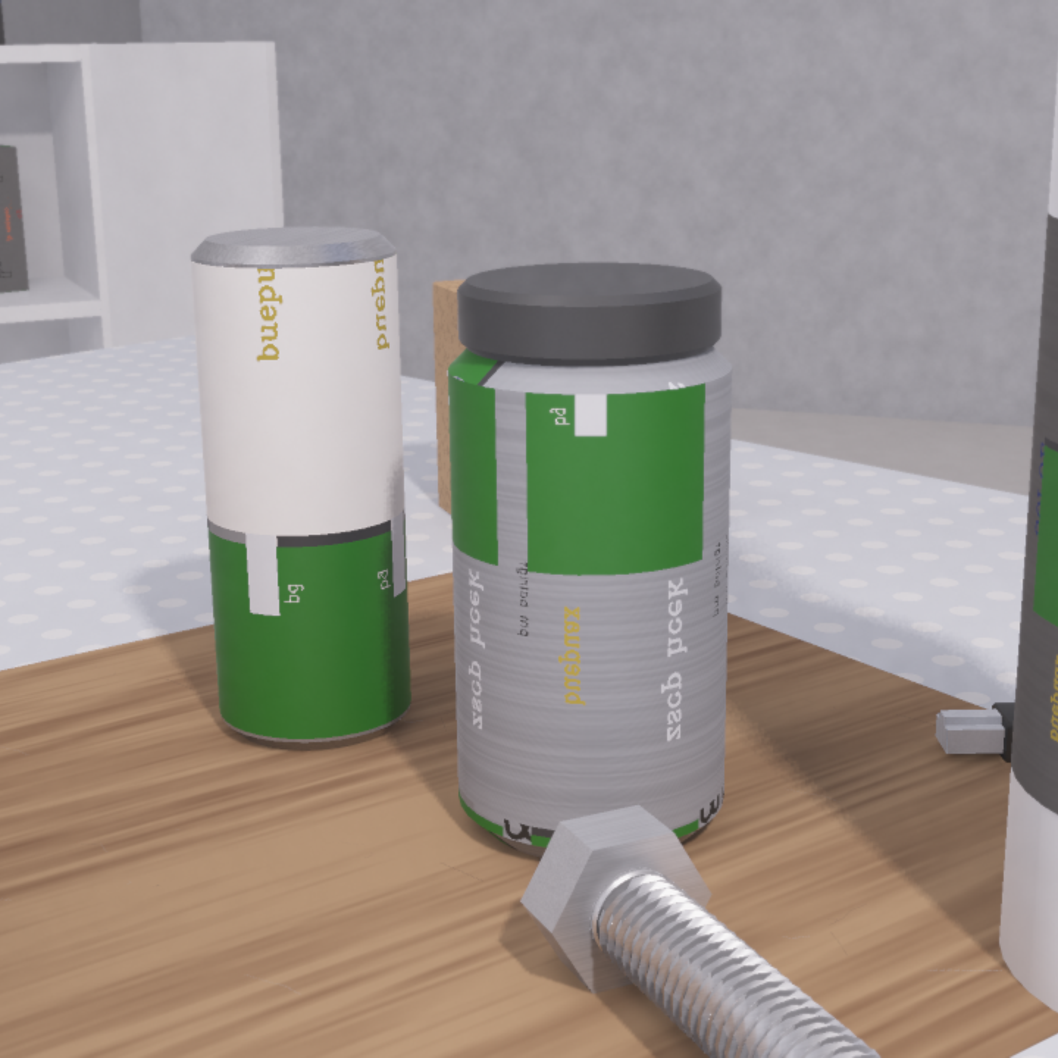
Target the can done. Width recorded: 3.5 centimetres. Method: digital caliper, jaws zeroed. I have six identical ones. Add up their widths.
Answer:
21 centimetres
